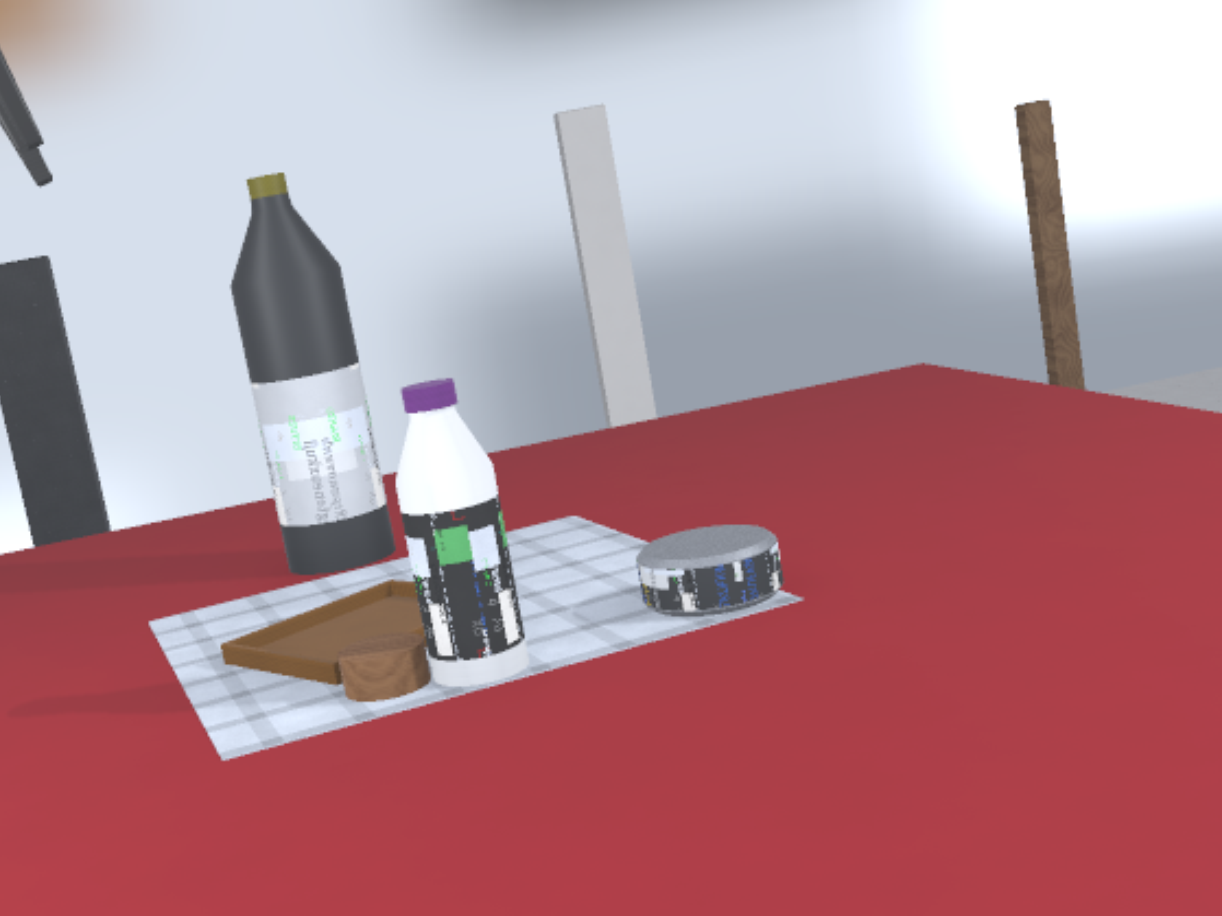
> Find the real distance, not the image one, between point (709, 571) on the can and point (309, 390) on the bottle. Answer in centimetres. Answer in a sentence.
A string stretched from point (709, 571) on the can to point (309, 390) on the bottle would measure 41 centimeters.
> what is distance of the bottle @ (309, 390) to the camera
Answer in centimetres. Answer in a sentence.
Seen from the camera, the bottle @ (309, 390) lies at a depth of 119 centimeters.
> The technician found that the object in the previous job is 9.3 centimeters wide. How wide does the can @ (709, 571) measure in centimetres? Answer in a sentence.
Width-wise, the can @ (709, 571) comes in at 8 centimeters.
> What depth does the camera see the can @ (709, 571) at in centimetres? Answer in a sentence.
The distance from the camera to the can @ (709, 571) is 90 centimeters.
